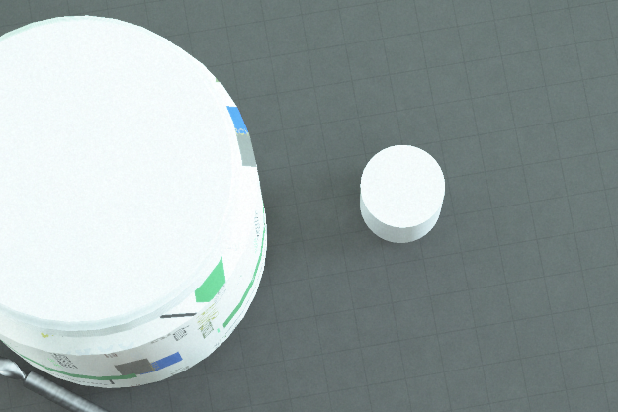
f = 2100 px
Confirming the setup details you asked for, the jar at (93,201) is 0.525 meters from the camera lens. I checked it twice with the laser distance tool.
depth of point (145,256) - 0.522 meters.
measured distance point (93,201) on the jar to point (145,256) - 0.019 meters.
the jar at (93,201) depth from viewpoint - 0.525 meters.
